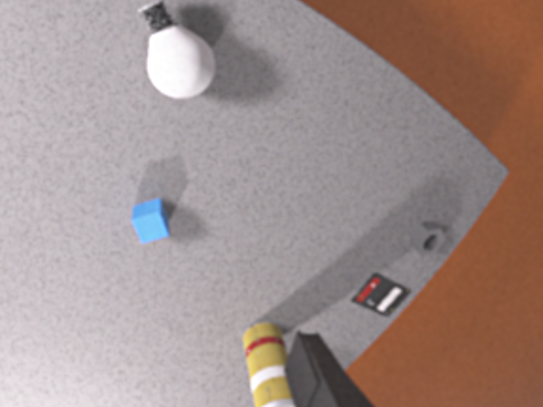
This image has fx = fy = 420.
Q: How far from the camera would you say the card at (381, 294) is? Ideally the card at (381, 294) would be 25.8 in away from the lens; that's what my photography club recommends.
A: 22.3 in.
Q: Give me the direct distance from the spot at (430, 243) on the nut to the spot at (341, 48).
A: 11.1 in.
